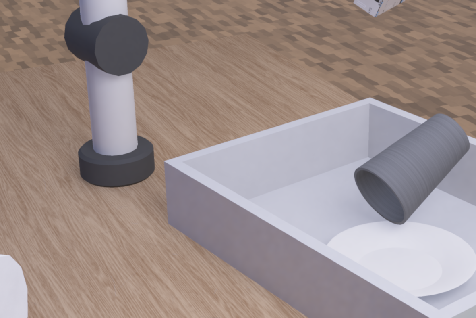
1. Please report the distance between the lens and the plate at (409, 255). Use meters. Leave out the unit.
0.993
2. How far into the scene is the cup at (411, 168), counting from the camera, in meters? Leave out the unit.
0.989
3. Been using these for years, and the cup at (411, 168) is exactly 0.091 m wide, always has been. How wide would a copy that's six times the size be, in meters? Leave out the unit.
0.546
